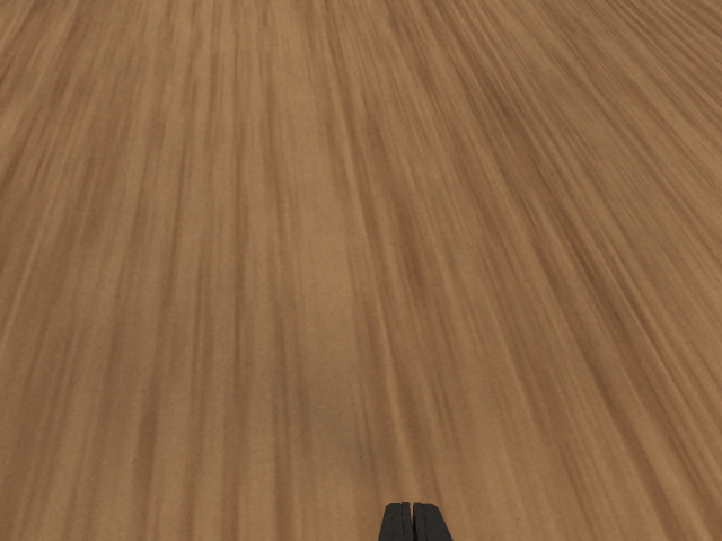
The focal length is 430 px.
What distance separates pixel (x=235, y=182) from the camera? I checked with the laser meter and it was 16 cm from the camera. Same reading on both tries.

16 cm.

